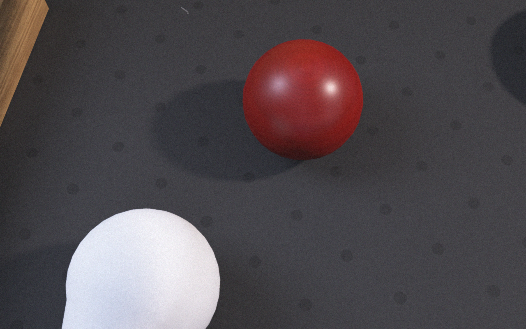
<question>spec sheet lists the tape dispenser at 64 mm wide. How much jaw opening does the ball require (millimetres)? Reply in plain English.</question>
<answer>The width of the ball is 41 mm.</answer>
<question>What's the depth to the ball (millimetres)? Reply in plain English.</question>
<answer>The scene depth at the ball is 210 mm.</answer>
